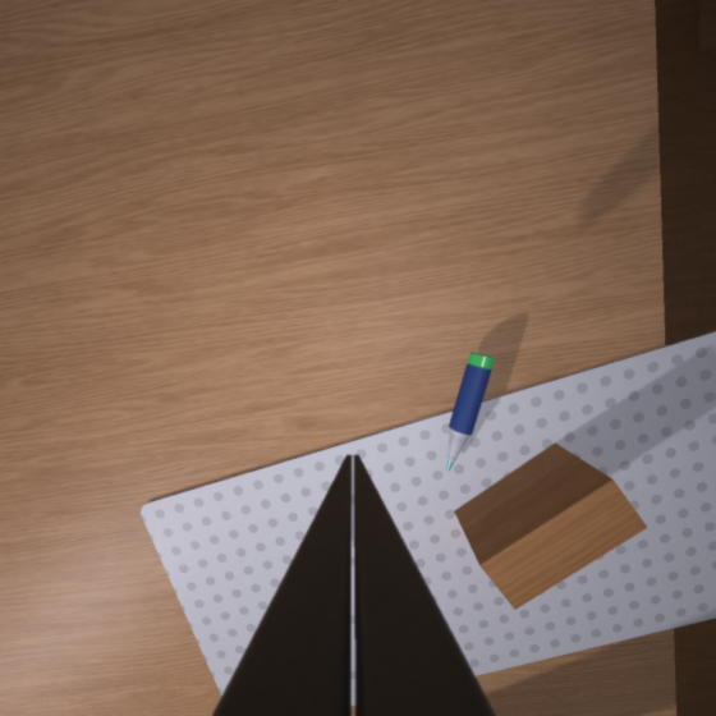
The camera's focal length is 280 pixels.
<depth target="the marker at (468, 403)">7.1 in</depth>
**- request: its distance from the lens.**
7.1 in

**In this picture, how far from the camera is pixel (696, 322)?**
36 in

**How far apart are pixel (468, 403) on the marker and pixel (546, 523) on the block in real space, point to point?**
2.9 in

